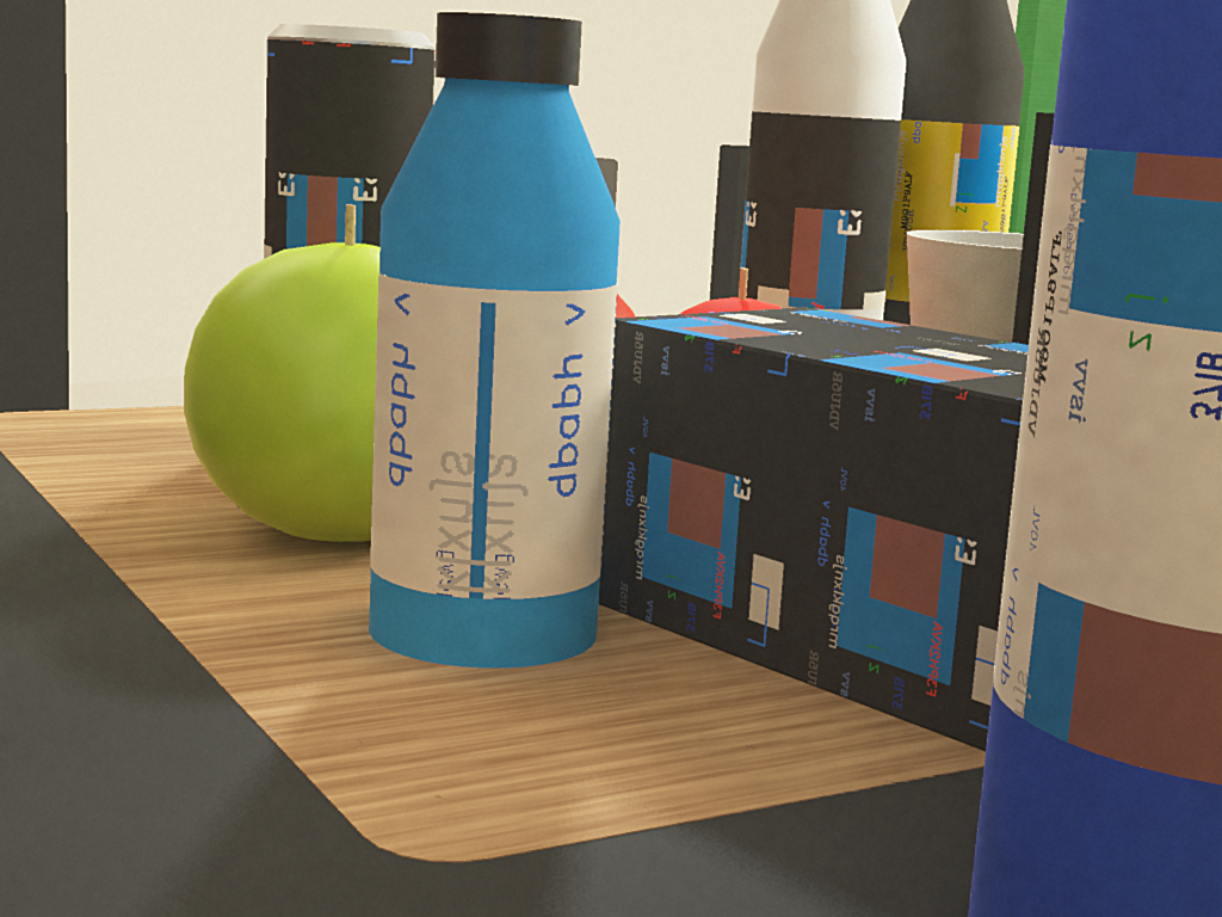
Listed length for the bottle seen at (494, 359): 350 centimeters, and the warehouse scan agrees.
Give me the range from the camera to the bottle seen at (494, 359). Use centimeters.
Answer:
34.4 centimeters
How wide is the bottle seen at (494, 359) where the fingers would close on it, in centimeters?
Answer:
4.9 centimeters
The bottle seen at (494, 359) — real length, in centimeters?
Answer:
It looks closer to 13.2 centimeters, so I'd double-check that 350 centimeters.
